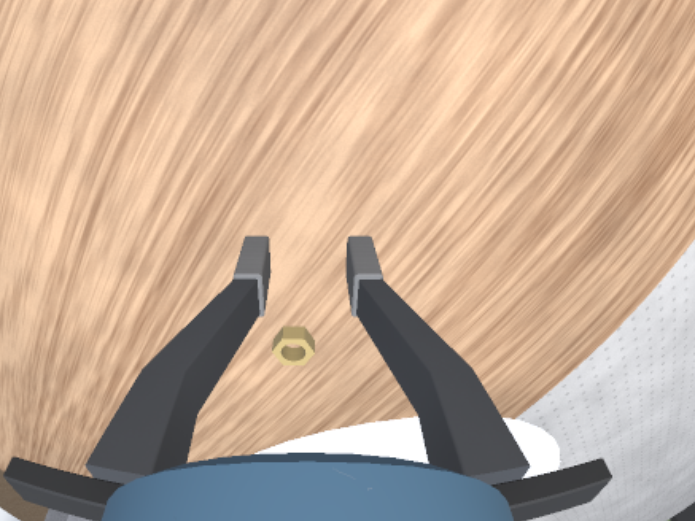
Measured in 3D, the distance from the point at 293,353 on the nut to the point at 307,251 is 2 in.
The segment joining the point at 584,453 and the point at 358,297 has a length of 11.4 in.
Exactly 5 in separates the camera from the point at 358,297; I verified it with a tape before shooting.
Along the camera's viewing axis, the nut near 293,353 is 7.1 in out.
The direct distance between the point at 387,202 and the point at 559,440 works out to 9.4 in.
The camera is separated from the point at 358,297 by 5 in.
